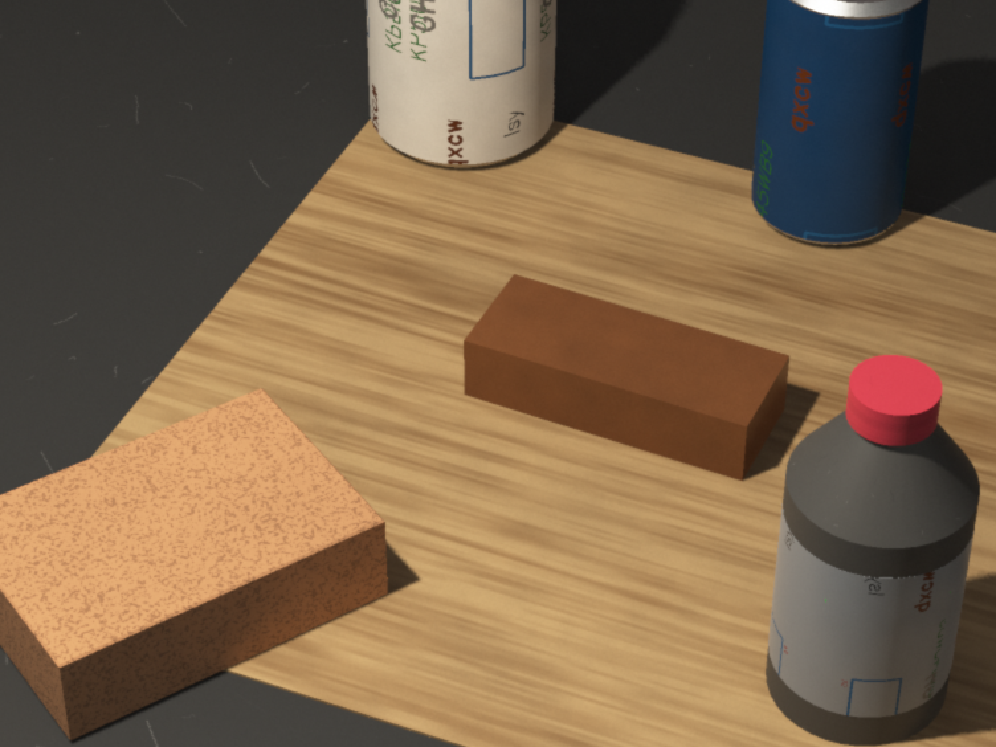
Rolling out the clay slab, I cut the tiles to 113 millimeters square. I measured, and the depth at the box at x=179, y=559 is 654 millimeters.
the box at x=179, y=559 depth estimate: 654 millimeters
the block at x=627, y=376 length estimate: 89 millimeters
